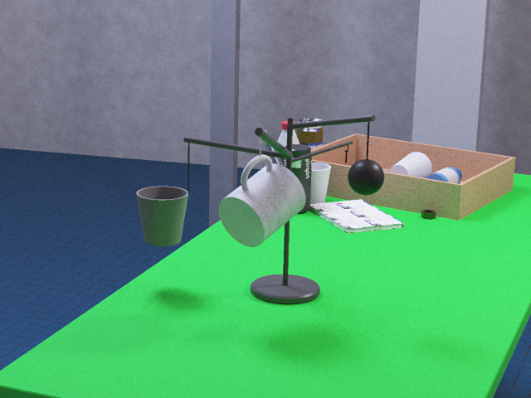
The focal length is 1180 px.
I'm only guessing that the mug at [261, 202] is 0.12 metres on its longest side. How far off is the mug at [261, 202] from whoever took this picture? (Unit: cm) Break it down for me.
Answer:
True size ≈ 13.7 cm
Edge pixels: (228, 232), (290, 170)
Size in the image = sqrt((290 - 228)^2 + (232 - 170)^2) = 88 px
Depth = focal length * true size / size in the image = 1180 * 13.7 / 88 = 183.7 cm
